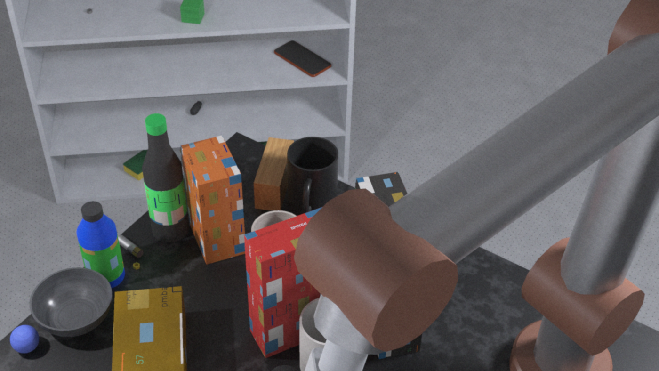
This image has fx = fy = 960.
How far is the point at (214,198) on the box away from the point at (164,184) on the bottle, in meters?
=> 0.088 m
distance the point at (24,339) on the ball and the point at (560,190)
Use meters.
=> 1.815 m
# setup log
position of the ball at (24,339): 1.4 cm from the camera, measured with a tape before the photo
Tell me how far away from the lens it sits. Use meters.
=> That 1.4 cm doesn't fit this picture. I'd estimate 1.358 m.
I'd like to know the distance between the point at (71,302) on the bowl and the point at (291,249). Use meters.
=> 0.398 m
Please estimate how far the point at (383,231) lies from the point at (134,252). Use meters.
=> 0.727 m
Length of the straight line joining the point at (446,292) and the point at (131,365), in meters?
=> 0.561 m
